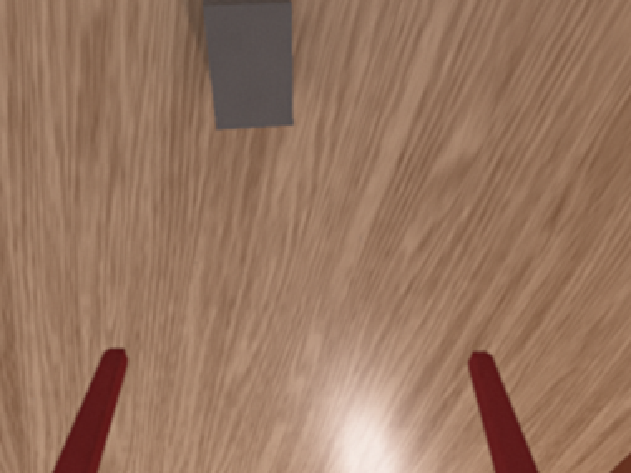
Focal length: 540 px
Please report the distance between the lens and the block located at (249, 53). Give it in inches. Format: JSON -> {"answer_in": 6.4}
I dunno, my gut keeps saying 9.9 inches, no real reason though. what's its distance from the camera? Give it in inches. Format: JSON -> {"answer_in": 6.4}
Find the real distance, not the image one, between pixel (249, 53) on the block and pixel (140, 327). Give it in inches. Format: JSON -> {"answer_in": 5.8}
